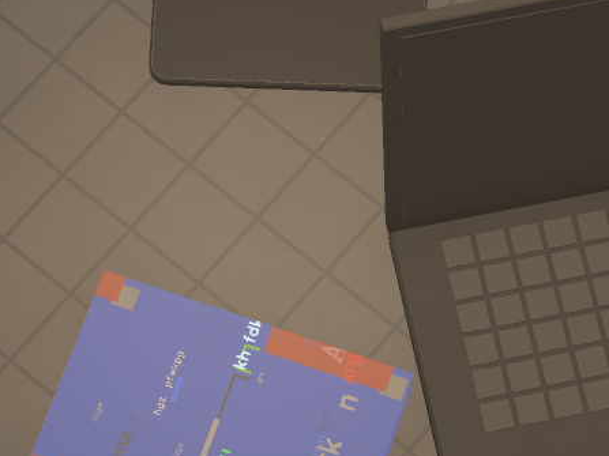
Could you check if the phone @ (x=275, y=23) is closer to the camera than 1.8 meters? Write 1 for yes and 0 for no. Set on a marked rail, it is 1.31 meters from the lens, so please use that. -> 1.
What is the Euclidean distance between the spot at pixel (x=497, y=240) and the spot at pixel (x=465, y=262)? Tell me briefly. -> 0.02 meters
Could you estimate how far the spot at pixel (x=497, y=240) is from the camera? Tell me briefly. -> 1.27 meters from the camera.
